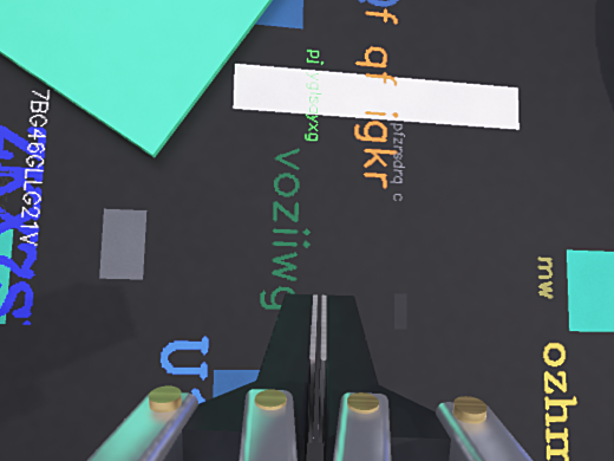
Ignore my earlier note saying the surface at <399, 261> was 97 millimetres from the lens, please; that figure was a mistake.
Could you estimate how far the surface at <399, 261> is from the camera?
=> The surface at <399, 261> sits 218 millimetres from the camera.
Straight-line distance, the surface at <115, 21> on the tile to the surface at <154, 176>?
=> From the surface at <115, 21> on the tile to the surface at <154, 176> it is 60 millimetres.
